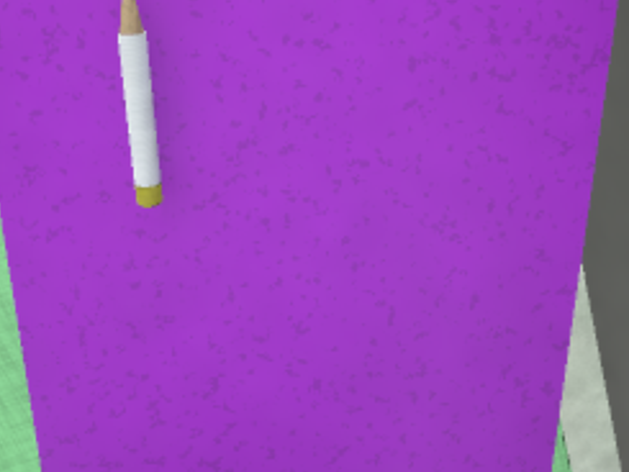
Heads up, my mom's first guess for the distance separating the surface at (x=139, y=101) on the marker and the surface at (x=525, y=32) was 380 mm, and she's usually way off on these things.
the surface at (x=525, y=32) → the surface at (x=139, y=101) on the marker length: 174 mm
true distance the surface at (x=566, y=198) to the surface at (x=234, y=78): 175 mm
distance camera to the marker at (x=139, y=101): 305 mm
